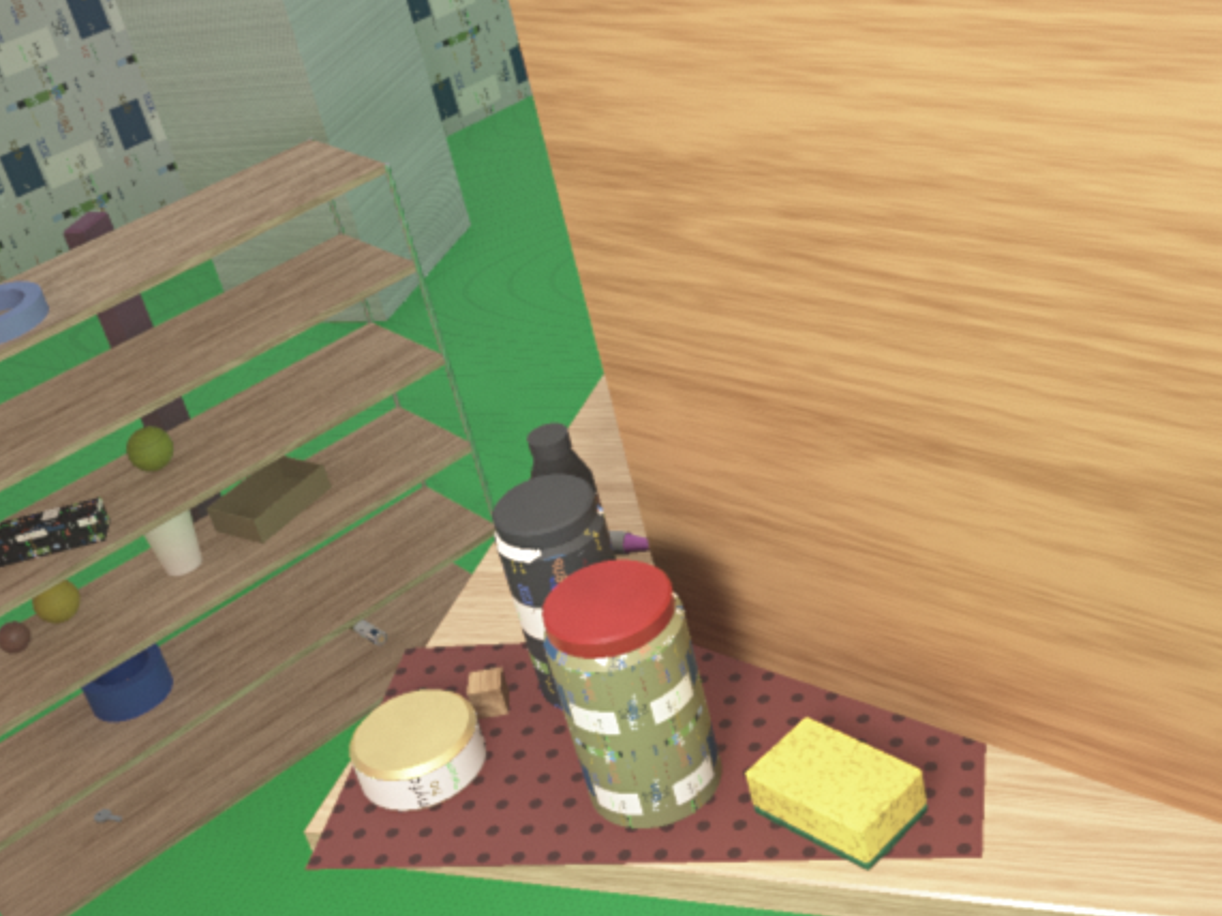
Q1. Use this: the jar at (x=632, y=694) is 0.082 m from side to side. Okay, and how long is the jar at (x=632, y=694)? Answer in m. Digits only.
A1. 0.164

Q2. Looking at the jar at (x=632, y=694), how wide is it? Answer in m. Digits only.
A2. 0.082

